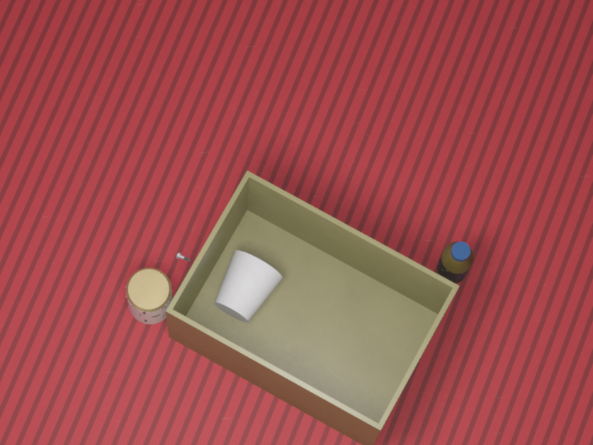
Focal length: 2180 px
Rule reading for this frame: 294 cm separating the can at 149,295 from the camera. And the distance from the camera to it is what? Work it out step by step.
Distance = 294.0 cm, as given
There's nothing to calculate: the depth is 294.0 cm.
